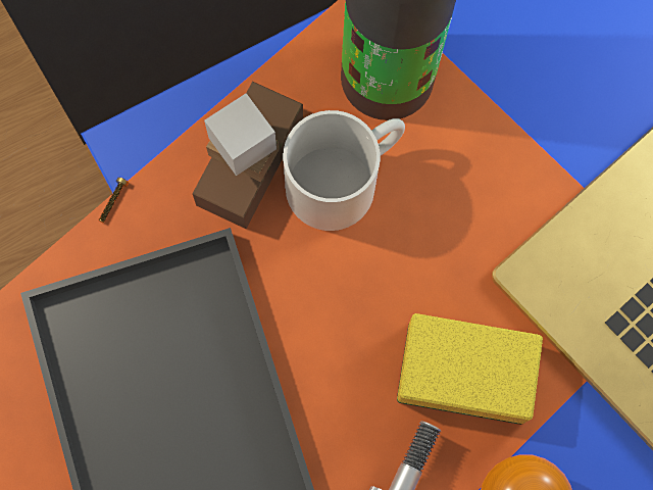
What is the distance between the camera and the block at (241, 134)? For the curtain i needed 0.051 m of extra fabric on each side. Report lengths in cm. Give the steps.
Real size: about 4.8 cm
Edges: (217, 149), (264, 118)
Size in the image = sqrt((264 - 217)^2 + (149 - 118)^2) = 56 px
Focal length: about 1110 px
Distance from the camera = focal length * real size / size in the image = 1110 * 4.8 / 56 = 95.1 cm
